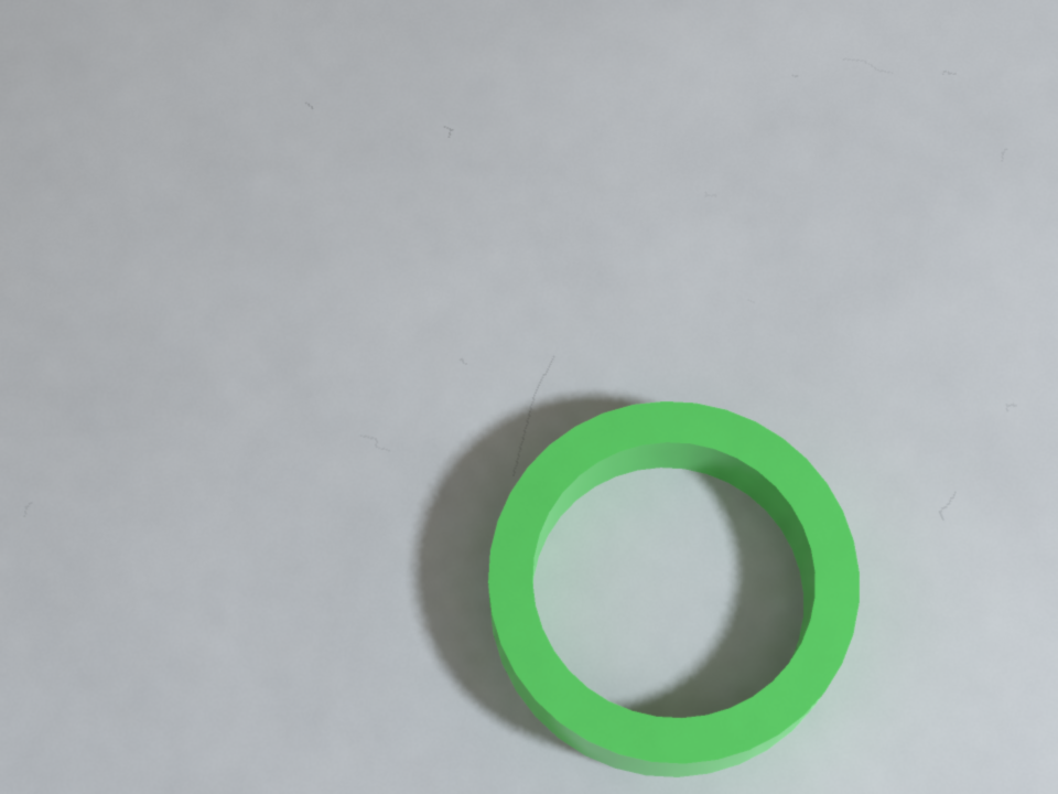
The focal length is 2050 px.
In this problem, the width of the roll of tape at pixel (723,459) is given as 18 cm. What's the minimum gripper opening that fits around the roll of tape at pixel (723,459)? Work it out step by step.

Physical size = 18.0 cm (from the question)
Answer: 18.0 cm
